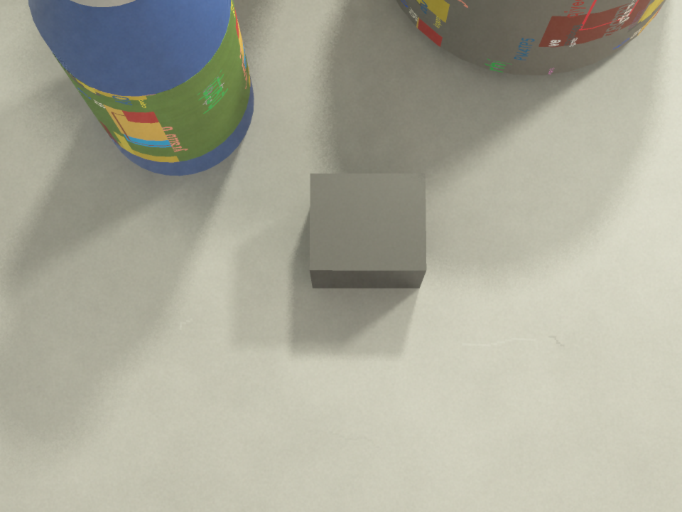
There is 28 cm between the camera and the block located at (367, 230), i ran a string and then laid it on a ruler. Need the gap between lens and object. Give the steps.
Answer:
Depth ~ 28.0 cm (your figure)
Answer: 28.0 cm
